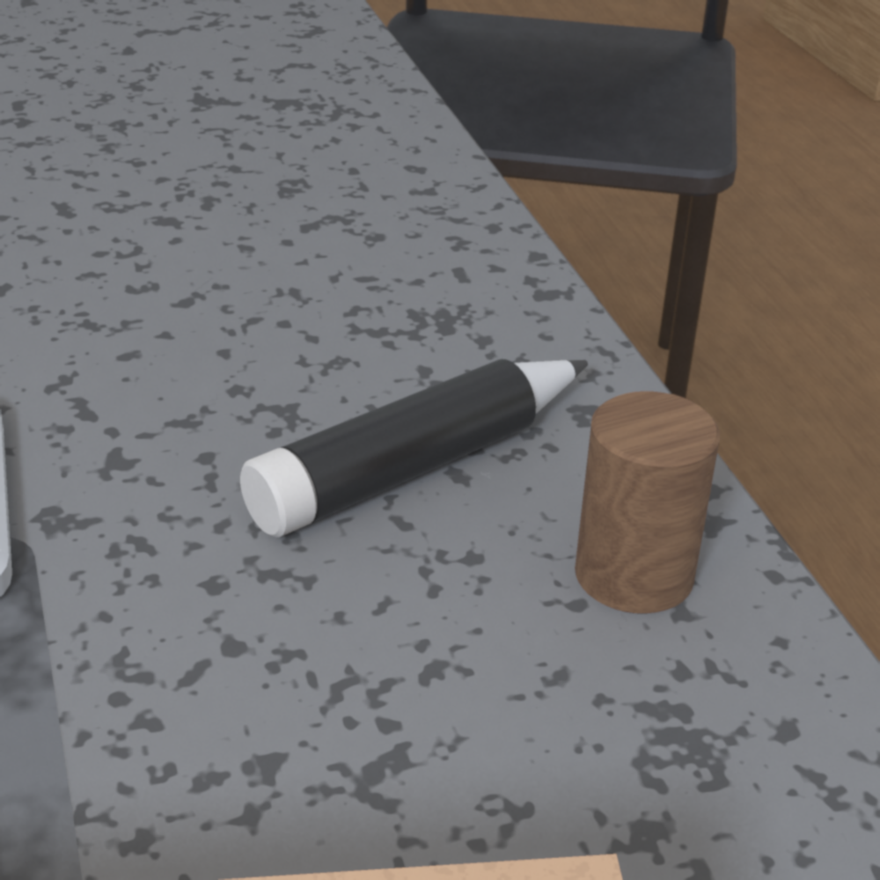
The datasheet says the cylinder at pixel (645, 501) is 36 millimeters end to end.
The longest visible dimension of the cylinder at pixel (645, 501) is 36 millimeters.
